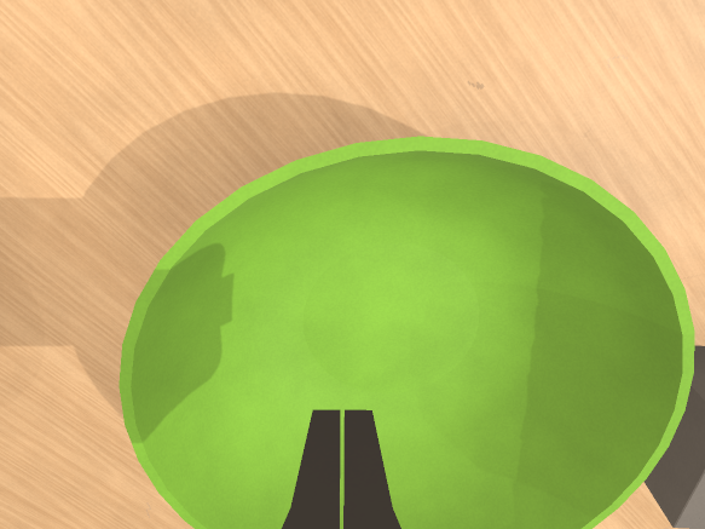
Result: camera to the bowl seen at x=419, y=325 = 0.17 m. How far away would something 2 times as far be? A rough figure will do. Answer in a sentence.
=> That would be 0.34 m.
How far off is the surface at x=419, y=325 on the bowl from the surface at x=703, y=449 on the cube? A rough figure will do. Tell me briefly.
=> Straight line: 0.09 m.
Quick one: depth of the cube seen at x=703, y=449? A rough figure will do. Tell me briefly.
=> 0.15 m from the camera.
